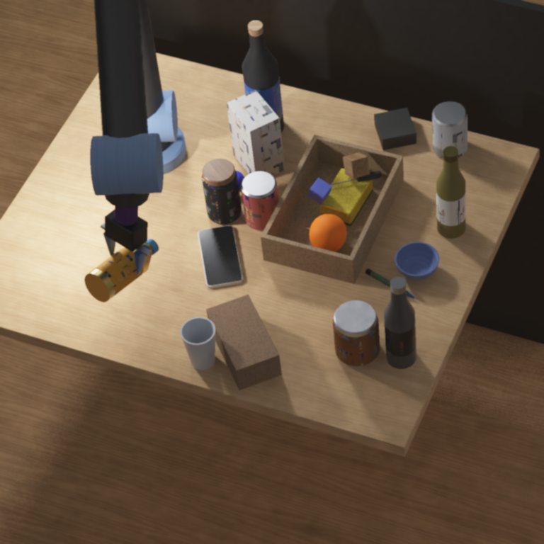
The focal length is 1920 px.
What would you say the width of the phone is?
about 0.08 meters
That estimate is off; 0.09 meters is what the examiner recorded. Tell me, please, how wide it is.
0.09 meters
